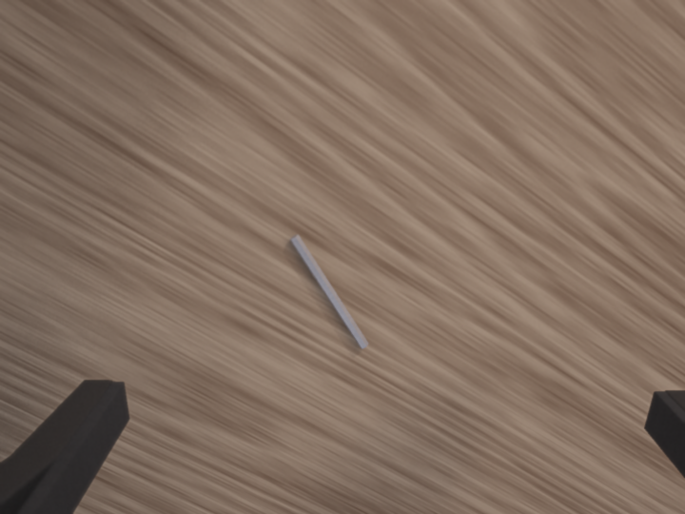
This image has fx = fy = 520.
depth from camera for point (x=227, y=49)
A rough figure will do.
The distance from the camera to point (x=227, y=49) is 13 cm.
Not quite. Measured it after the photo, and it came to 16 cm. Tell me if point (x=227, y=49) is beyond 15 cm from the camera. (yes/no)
yes
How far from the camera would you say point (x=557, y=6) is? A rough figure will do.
Point (x=557, y=6) is at a depth of 16 cm.
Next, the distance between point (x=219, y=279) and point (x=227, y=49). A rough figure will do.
Taking depth into account, point (x=219, y=279) and point (x=227, y=49) are 8 cm apart.
